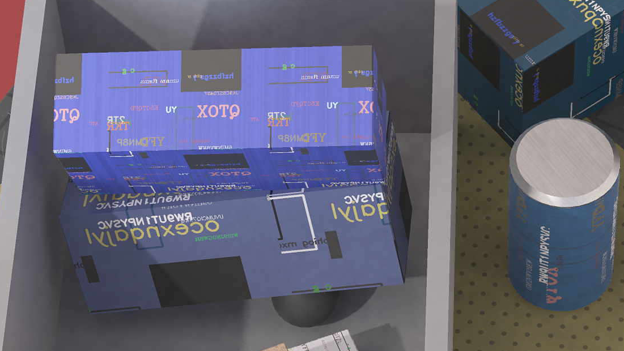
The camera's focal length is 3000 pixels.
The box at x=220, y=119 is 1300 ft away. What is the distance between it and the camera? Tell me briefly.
1300 ft can't be right. It looks like about 5.6 ft.
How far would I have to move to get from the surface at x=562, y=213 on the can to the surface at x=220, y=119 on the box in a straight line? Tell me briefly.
roughly 0.7 ft
